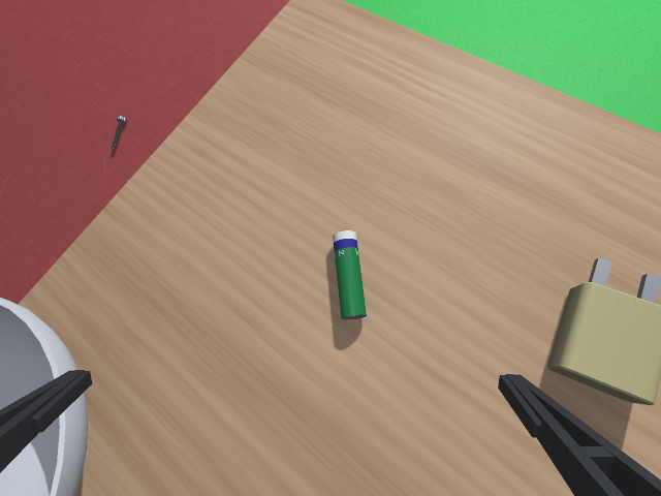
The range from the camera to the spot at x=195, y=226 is 0.25 m.
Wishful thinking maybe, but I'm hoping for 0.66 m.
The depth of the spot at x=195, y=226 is 0.25 m.
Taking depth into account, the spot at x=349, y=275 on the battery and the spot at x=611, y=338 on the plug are 0.13 m apart.
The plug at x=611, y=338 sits 0.17 m from the camera.
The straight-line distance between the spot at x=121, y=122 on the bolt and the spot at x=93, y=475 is 0.24 m.
